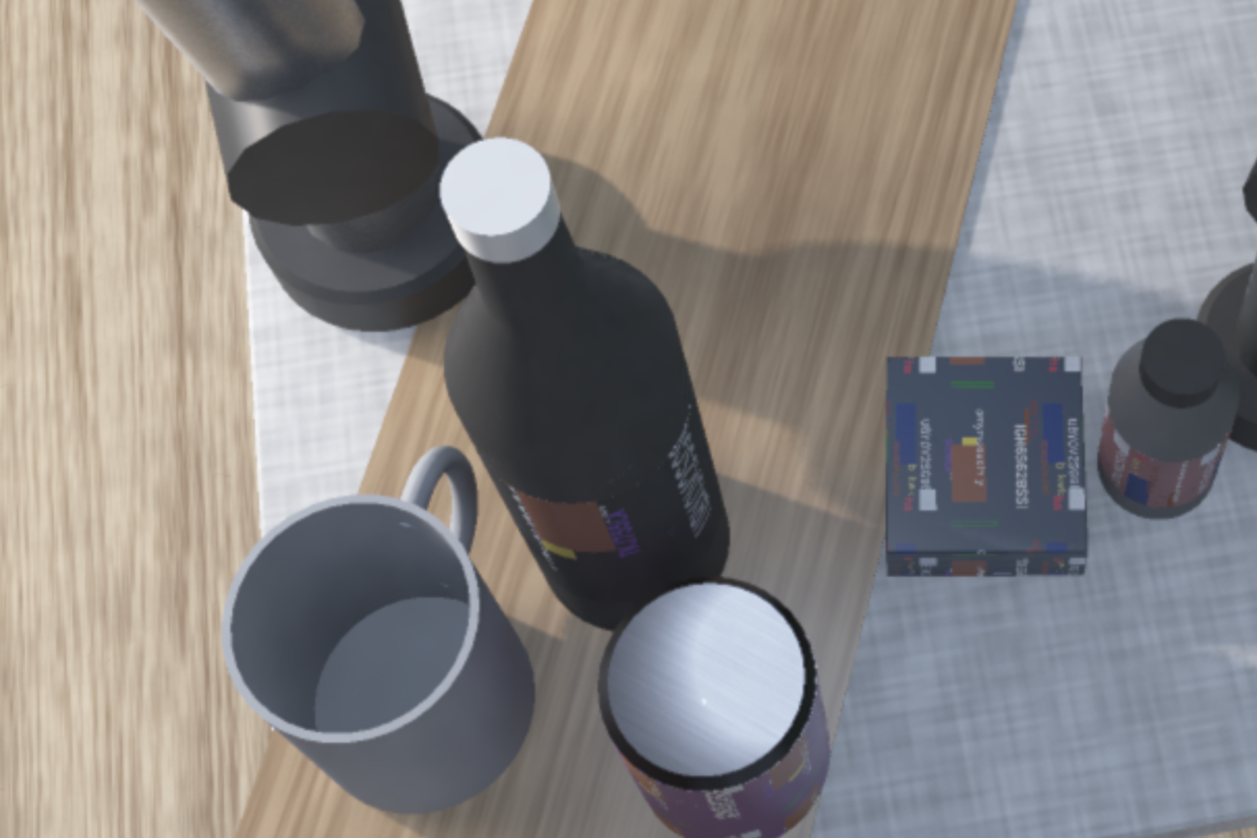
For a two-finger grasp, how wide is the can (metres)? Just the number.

0.07

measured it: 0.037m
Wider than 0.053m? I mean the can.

no

